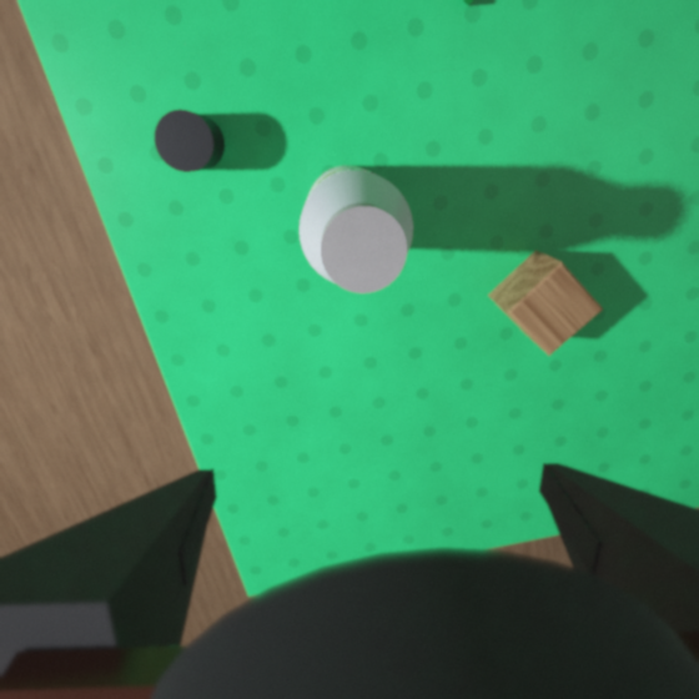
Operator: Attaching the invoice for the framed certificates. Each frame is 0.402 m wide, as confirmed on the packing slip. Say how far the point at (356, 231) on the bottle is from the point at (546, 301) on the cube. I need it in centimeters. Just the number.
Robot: 17.1
